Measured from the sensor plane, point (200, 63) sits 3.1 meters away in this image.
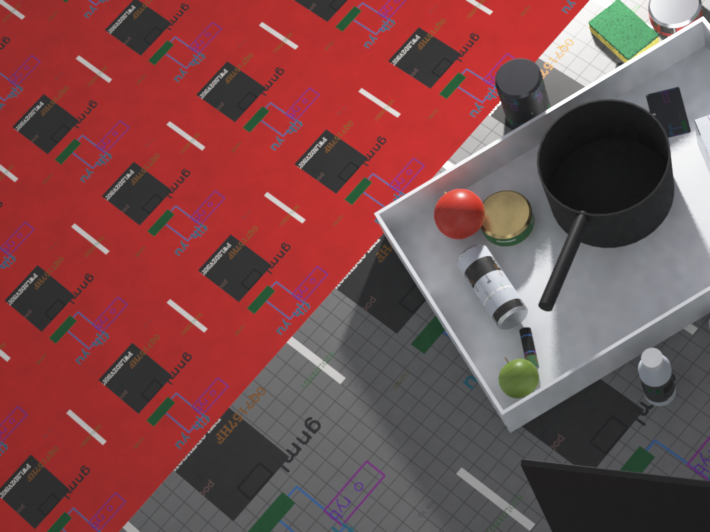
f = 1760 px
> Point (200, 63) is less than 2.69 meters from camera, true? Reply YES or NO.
NO.
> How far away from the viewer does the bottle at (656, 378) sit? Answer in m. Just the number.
1.86
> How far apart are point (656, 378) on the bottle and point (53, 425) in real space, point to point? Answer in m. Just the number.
1.29
